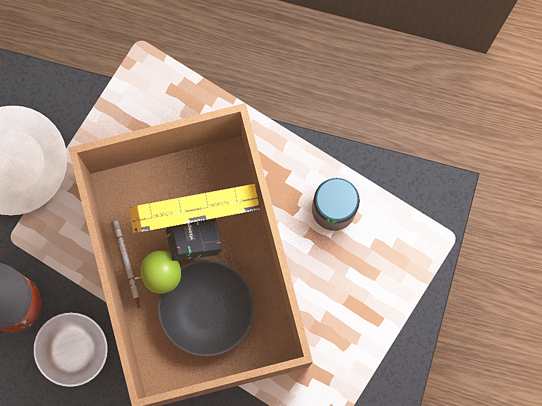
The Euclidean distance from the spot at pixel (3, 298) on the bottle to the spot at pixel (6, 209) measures 0.3 m.
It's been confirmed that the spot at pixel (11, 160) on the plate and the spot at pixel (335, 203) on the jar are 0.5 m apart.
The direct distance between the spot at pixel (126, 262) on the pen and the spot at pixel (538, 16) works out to 1.1 m.
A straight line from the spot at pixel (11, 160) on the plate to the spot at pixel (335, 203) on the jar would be 0.5 m long.
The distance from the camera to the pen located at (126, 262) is 2.8 m.
